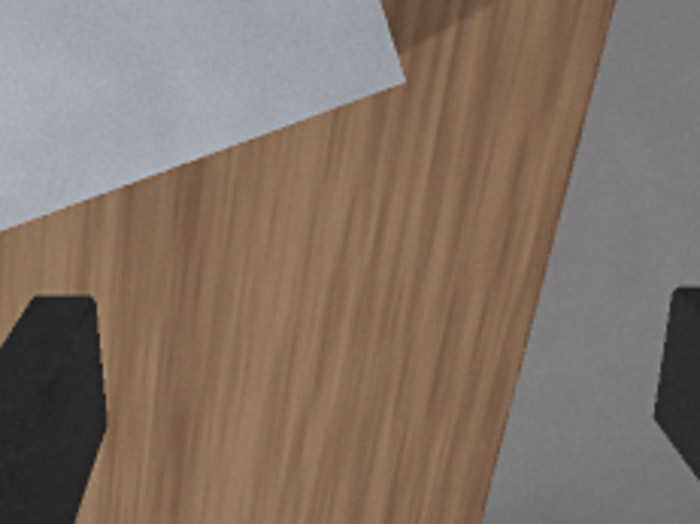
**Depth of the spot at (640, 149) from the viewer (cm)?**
110 centimeters

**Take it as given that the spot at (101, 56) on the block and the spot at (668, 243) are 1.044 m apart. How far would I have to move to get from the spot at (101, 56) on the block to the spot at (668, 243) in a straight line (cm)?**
104.4 centimeters

